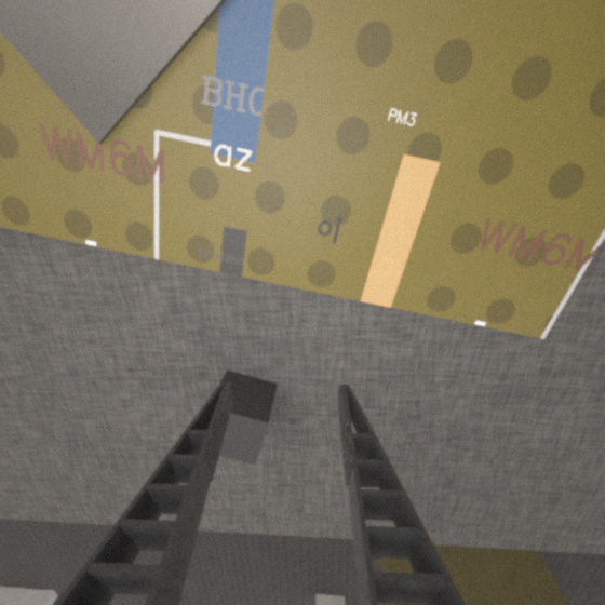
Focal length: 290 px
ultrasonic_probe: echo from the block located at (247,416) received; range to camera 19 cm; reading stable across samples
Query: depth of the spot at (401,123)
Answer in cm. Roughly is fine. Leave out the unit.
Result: 16
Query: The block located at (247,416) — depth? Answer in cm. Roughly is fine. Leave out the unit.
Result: 19
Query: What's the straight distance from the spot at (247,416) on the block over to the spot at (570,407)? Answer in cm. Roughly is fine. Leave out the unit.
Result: 24
